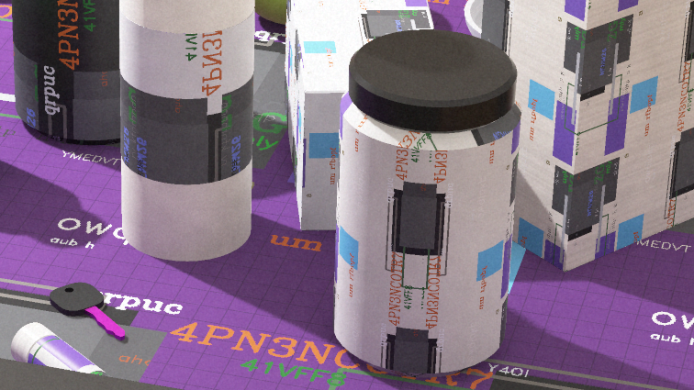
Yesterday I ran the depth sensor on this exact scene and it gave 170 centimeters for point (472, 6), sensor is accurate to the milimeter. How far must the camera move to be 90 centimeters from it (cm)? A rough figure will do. 80
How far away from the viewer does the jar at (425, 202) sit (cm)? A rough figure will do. 131
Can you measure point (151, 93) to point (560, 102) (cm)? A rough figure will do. 22
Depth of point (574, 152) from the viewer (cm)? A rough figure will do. 143
